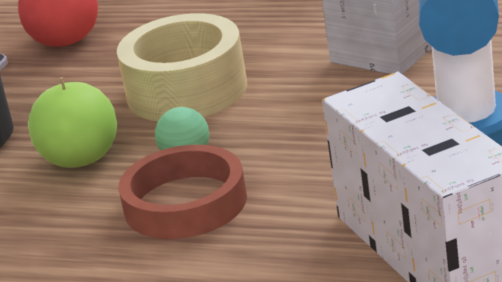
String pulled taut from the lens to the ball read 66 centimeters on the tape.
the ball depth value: 66 centimeters
